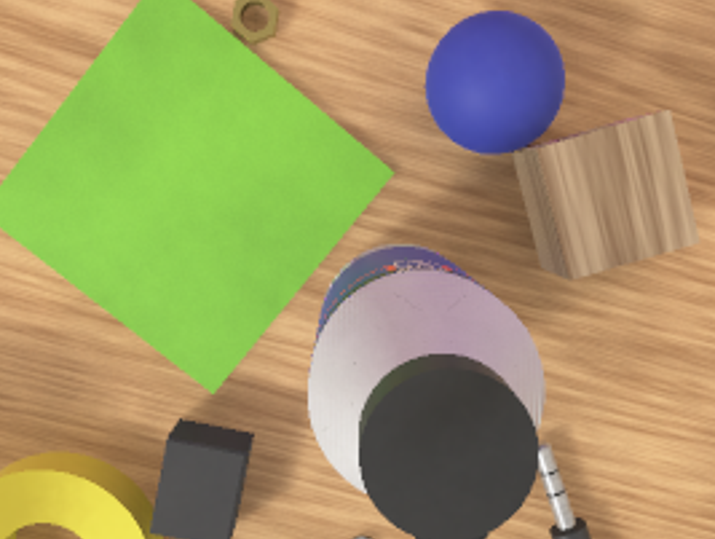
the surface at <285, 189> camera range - 286 mm.
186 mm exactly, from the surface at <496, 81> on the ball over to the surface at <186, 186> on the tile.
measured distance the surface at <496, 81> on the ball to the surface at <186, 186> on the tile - 186 mm.
